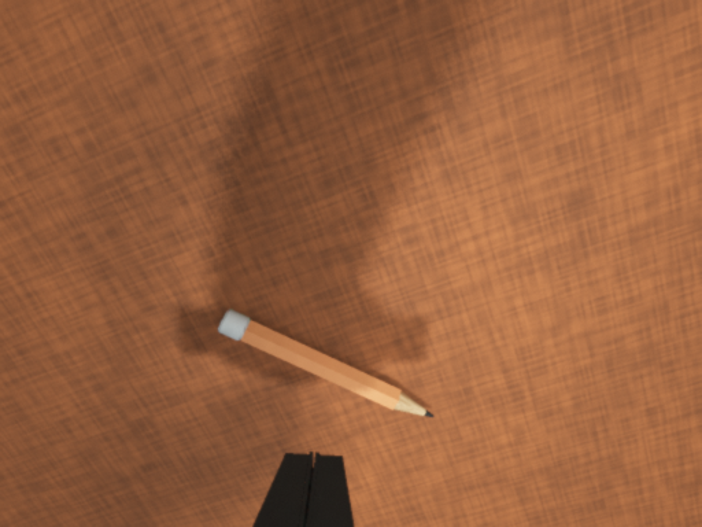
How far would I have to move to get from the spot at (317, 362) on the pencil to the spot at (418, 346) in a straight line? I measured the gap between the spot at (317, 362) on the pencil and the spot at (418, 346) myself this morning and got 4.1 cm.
4.1 cm
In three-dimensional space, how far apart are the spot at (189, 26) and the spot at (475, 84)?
9.3 cm
